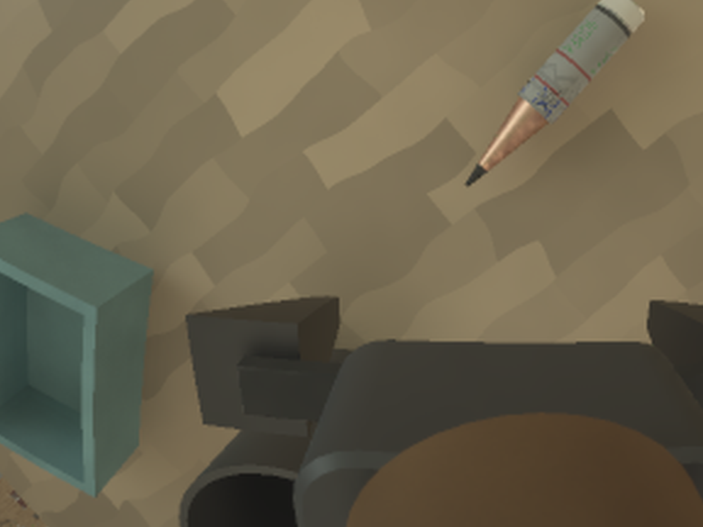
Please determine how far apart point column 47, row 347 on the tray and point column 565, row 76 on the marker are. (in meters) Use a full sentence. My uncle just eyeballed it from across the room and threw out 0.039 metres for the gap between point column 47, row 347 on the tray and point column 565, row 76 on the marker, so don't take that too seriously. The 3D distance between point column 47, row 347 on the tray and point column 565, row 76 on the marker comes to 0.282 m.
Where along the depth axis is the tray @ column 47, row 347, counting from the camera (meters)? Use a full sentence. The range from the camera to the tray @ column 47, row 347 is 0.294 m.
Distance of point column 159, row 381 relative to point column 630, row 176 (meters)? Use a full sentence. A string stretched from point column 630, row 176 to point column 159, row 381 would measure 0.235 m.
